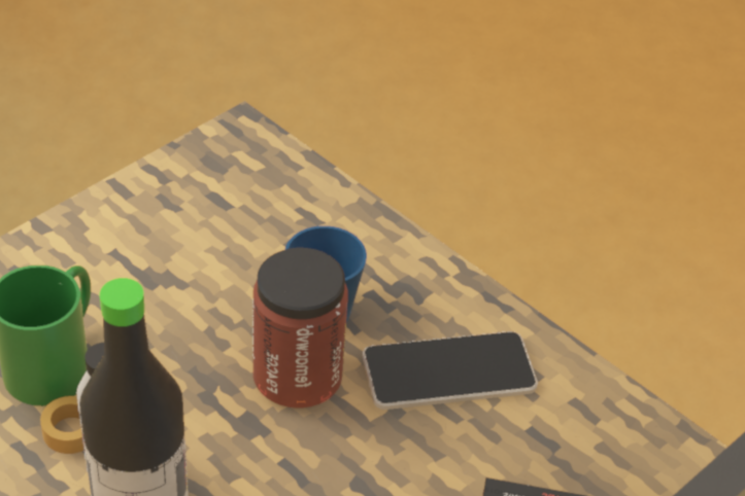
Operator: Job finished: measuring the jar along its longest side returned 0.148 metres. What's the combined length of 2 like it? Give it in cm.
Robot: 29.6 cm
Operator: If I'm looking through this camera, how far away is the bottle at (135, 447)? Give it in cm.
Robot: Approx. 112 cm
